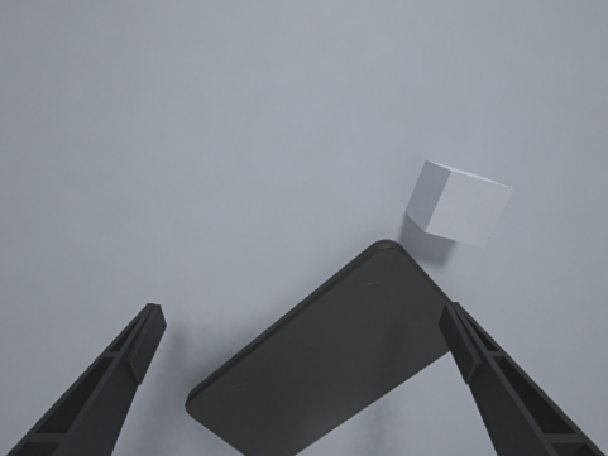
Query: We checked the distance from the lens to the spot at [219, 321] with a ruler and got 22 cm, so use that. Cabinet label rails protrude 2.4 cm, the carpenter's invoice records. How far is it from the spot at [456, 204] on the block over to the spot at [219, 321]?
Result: 16.3 cm
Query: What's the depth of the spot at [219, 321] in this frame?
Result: 22 cm
